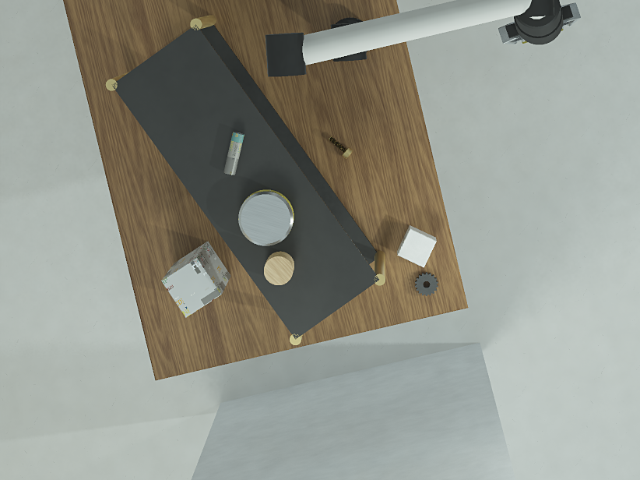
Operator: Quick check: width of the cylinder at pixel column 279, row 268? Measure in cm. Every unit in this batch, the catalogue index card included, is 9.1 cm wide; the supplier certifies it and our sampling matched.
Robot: 5 cm
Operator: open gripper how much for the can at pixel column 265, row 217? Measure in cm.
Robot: 9 cm
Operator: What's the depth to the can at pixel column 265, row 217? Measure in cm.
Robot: 315 cm
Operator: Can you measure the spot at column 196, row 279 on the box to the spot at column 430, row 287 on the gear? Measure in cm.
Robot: 43 cm
